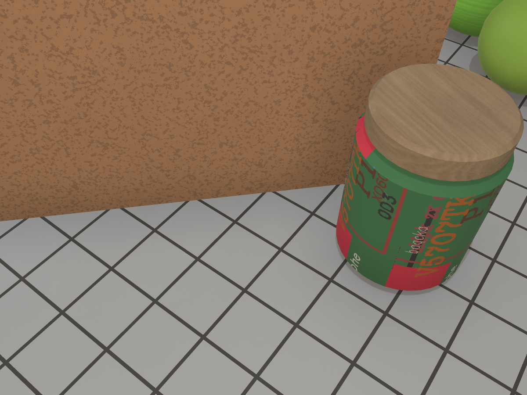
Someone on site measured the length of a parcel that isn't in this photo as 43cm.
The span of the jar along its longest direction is 11cm.
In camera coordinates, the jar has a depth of 20cm.
